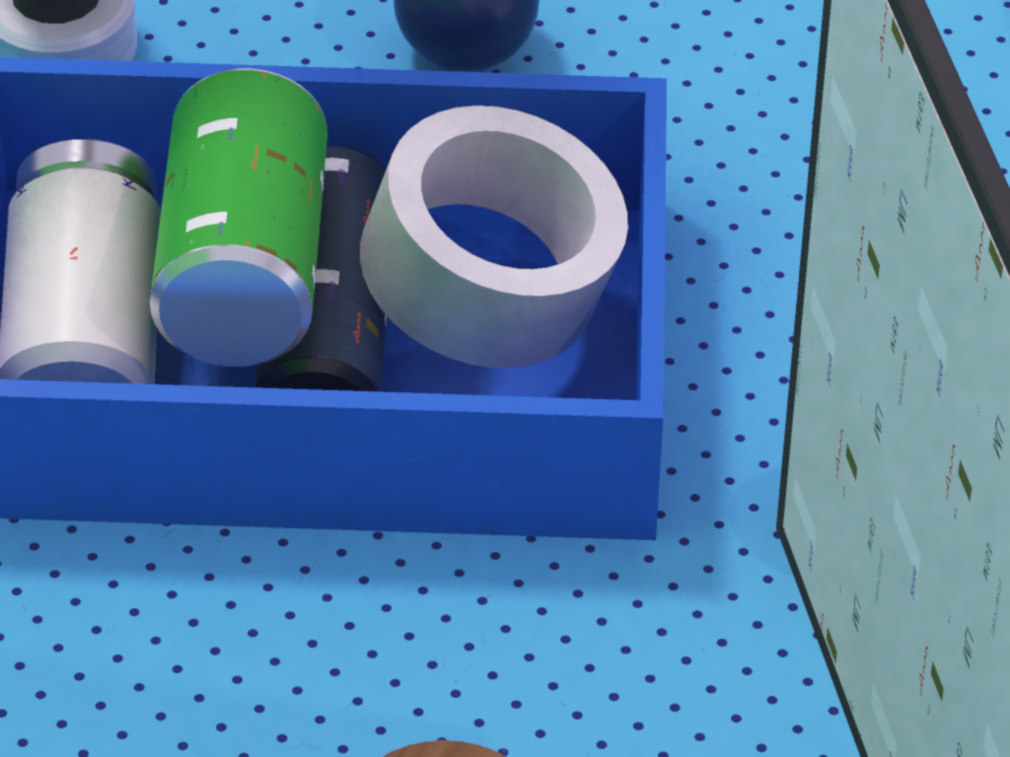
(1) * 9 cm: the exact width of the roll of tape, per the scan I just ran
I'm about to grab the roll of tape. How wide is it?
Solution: 9 cm
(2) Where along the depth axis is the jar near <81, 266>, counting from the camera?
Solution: 155 cm
